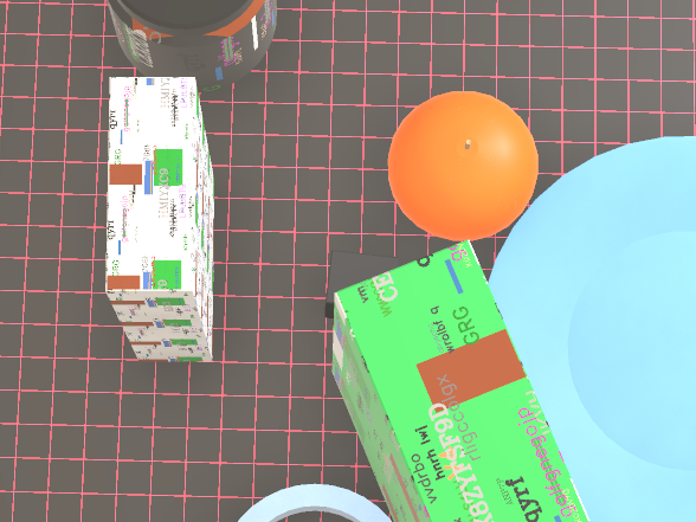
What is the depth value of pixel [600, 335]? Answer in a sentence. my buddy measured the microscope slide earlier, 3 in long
Pixel [600, 335] sits about 44.2 in away.
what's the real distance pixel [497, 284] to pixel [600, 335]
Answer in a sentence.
It's about 2.4 in.
